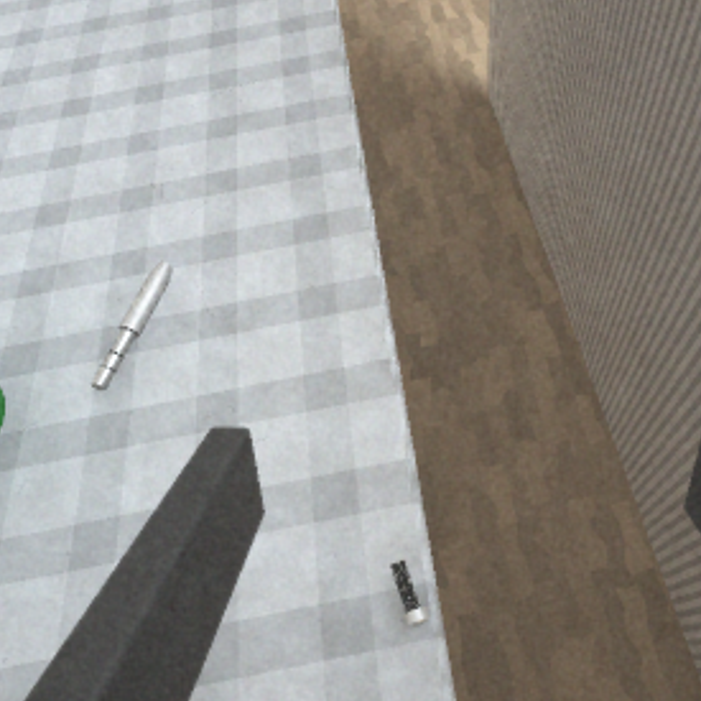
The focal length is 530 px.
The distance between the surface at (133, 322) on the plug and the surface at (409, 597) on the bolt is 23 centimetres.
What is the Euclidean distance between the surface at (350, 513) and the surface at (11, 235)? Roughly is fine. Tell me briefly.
I get 33 centimetres.
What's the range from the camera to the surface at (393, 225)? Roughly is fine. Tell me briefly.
That's 158 centimetres.
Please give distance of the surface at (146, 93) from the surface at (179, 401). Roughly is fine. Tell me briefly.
It comes to 30 centimetres.
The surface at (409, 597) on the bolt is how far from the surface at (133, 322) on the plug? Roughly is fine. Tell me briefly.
23 centimetres
